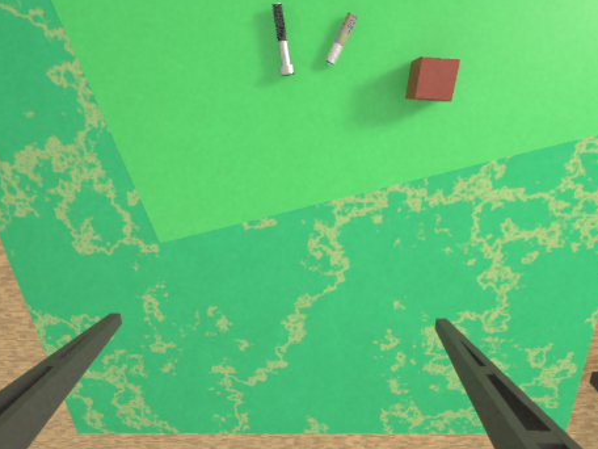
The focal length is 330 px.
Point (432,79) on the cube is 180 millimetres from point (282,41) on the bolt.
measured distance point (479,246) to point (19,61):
680 millimetres
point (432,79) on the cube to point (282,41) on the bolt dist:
180 millimetres
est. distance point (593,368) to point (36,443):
3380 millimetres
